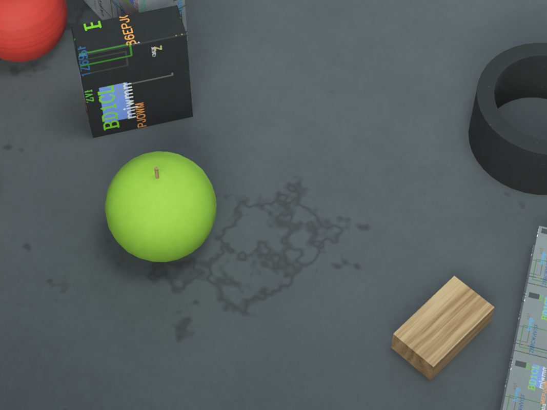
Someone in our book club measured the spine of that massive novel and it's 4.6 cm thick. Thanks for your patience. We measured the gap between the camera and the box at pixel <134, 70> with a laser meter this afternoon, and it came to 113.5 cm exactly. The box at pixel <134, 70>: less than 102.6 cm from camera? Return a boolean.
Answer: false
